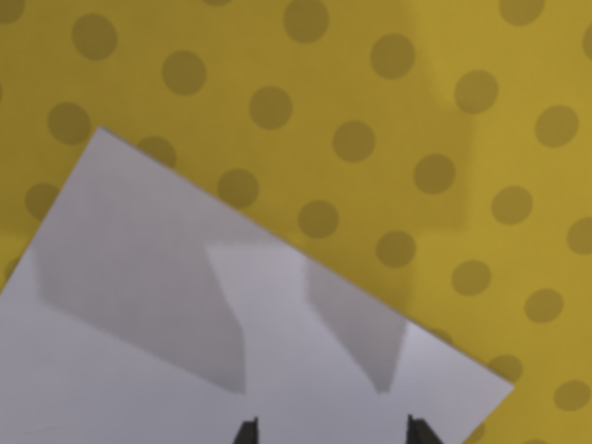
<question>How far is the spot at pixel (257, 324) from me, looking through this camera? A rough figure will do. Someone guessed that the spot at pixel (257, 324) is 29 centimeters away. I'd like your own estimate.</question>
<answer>14 centimeters</answer>
